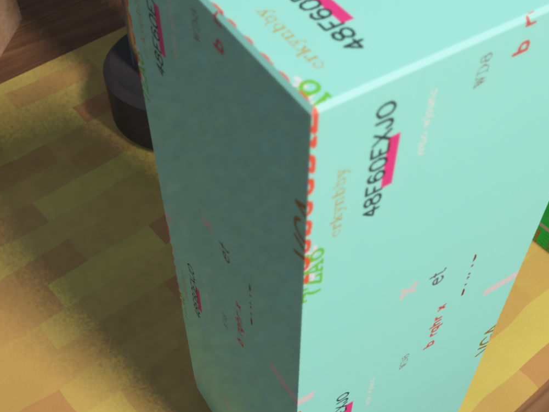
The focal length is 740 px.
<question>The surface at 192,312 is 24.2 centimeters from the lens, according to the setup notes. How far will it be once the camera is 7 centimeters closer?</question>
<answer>That would be 17.2 centimeters.</answer>
